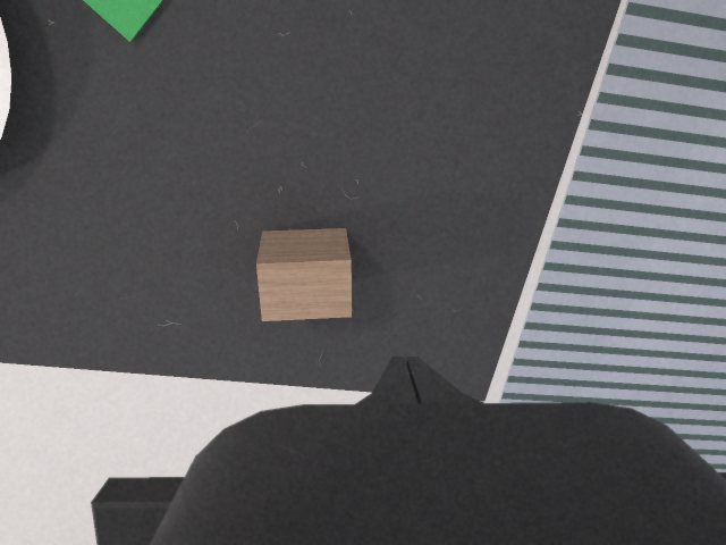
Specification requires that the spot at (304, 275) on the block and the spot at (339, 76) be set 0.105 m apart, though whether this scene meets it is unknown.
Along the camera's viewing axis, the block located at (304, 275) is 0.235 m out.
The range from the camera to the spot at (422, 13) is 0.226 m.
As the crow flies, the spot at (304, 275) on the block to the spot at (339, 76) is 0.087 m.
